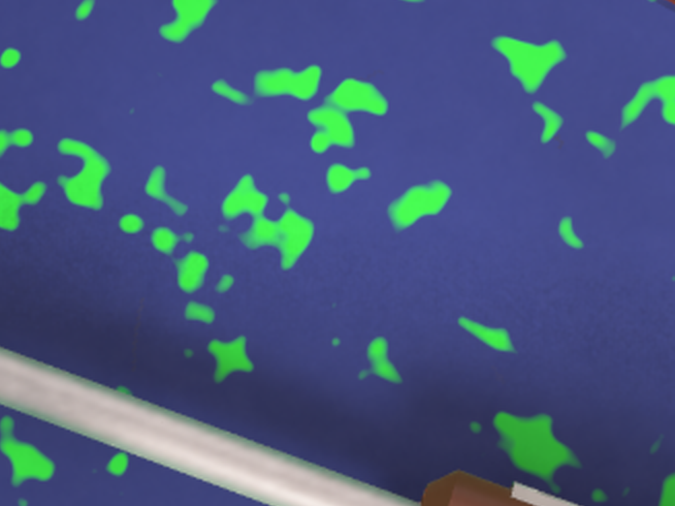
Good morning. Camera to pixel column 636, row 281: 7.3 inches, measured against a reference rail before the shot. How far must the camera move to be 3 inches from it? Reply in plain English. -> That would be 4.3 inches.
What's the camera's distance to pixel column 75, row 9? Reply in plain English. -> The camera depth at pixel column 75, row 9 is 7.9 inches.
